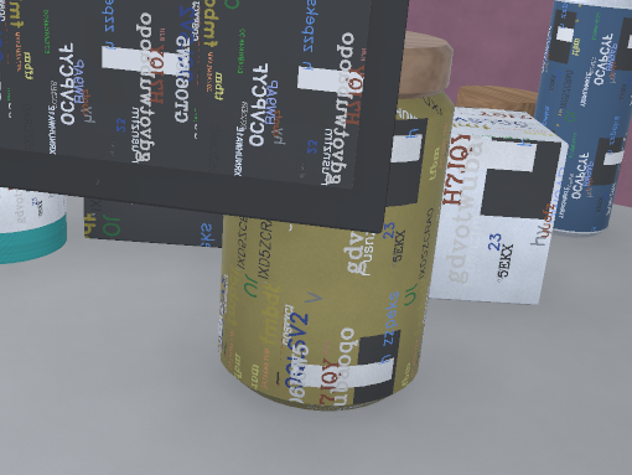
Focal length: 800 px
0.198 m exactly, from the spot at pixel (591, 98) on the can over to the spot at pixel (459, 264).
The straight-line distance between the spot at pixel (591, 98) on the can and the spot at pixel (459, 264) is 0.198 m.
